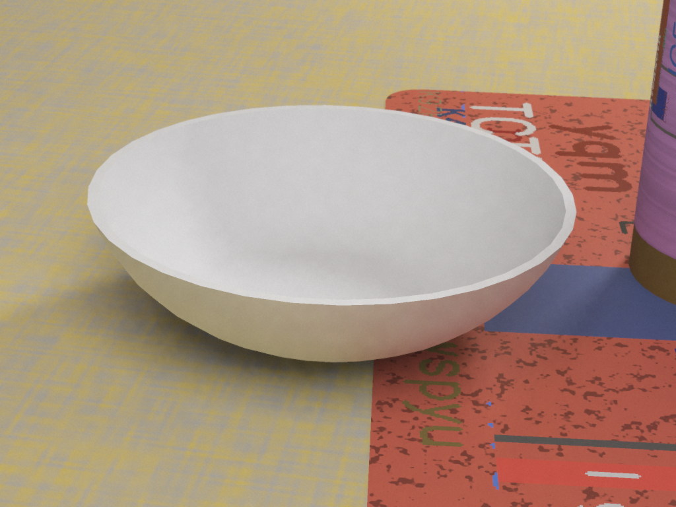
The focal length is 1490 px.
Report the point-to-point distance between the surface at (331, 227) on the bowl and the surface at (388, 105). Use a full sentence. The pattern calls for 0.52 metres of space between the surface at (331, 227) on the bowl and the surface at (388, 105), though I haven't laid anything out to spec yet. A string stretched from the surface at (331, 227) on the bowl to the surface at (388, 105) would measure 0.135 metres.
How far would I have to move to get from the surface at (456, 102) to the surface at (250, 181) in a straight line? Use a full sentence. The segment joining the surface at (456, 102) and the surface at (250, 181) has a length of 0.154 metres.
